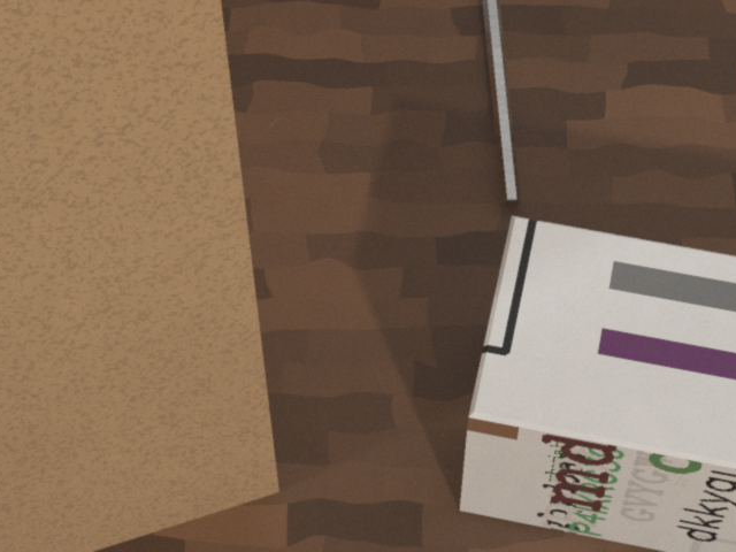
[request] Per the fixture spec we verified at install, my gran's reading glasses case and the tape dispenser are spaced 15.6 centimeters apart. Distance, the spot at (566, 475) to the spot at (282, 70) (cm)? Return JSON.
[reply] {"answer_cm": 13}
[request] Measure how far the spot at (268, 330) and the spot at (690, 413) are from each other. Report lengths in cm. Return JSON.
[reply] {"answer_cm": 9.8}
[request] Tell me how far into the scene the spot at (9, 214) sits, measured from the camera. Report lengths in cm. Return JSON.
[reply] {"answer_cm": 23.9}
